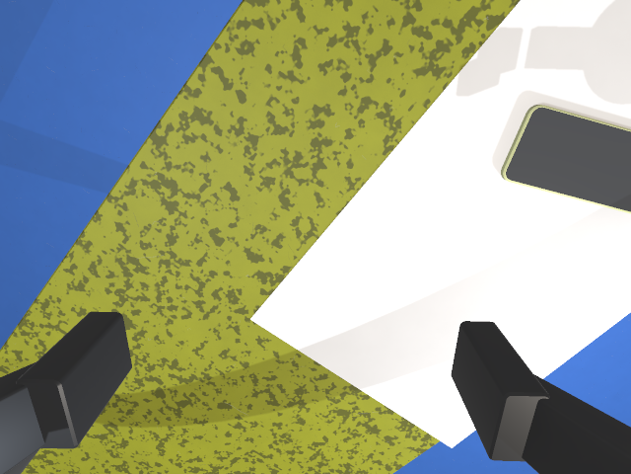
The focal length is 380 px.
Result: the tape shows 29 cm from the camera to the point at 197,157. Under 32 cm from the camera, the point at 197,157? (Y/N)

Y.

